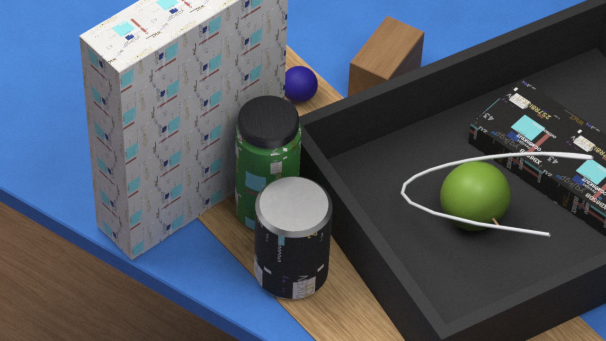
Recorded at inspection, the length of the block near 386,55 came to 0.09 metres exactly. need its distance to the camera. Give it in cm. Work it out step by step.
Real size = 9.0 cm (given)
Opposite edges: (365, 89), (414, 27)
Apparent size = √((414 - 365)² + (89 - 27)²) = 79 px
Focal length ≈ 1900 px
Depth = focal length × real size / apparent size = 1900 × 9.0 / 79 = 216.5 cm
